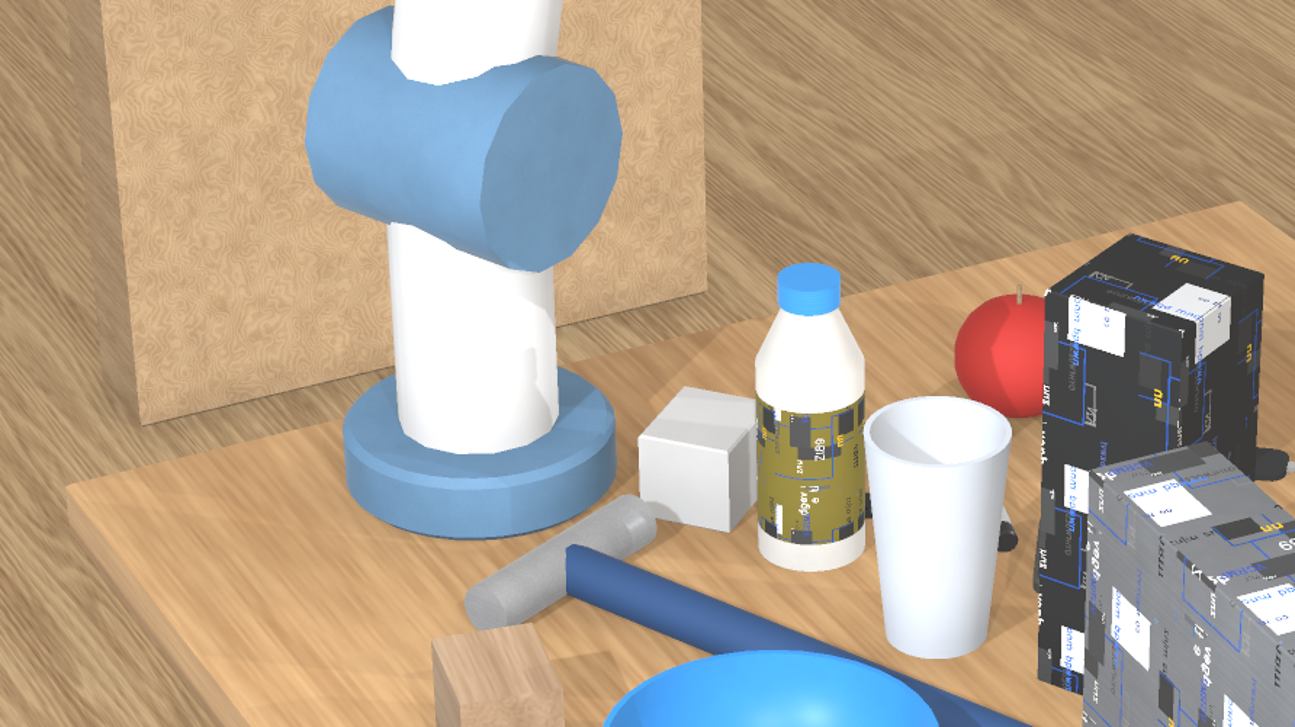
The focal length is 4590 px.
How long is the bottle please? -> 0.15 m
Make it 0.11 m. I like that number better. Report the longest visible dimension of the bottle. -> 0.15 m
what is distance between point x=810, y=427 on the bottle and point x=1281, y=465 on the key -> 0.27 m
